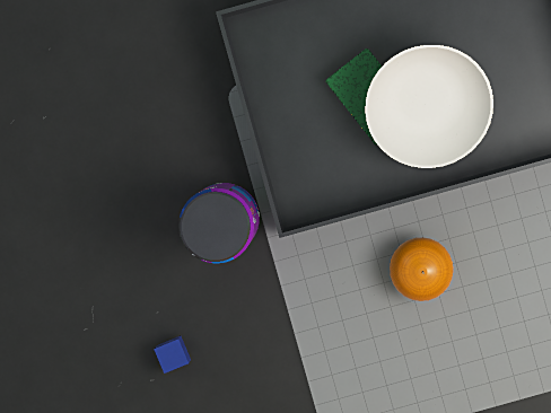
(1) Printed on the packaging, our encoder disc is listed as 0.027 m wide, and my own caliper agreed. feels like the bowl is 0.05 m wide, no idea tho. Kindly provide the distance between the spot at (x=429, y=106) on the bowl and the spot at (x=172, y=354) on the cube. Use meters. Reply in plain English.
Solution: That's roughly 0.41 m.
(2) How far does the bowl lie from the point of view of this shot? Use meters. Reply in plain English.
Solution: I'd estimate 1.99 m.
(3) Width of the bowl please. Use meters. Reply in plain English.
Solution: It's about 0.14 m across.
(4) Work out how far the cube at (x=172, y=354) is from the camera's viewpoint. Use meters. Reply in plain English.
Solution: It's roughly 2 m from the lens.
